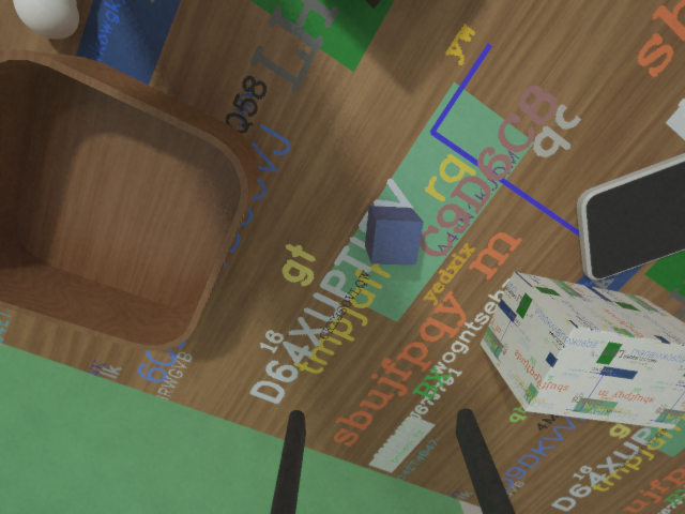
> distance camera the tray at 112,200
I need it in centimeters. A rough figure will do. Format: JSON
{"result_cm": 22}
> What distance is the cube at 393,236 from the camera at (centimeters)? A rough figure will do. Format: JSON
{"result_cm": 22}
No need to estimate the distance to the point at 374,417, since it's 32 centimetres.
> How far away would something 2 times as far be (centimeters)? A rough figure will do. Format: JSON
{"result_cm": 64}
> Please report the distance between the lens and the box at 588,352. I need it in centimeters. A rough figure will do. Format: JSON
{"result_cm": 22}
